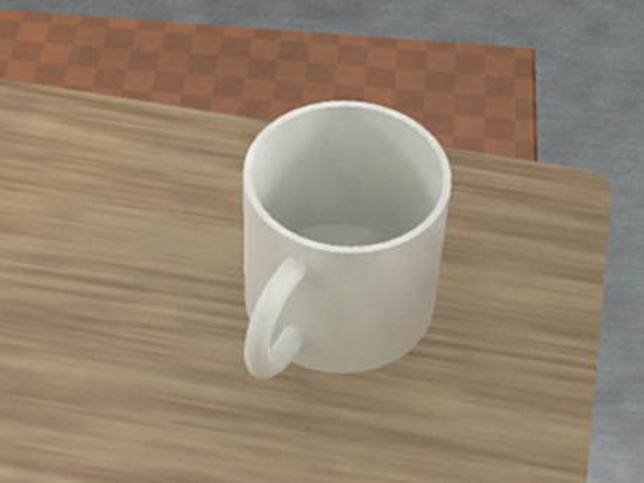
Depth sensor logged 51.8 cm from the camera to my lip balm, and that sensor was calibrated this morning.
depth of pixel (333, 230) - 70.1 cm.
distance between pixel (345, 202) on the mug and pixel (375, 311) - 8.4 cm.
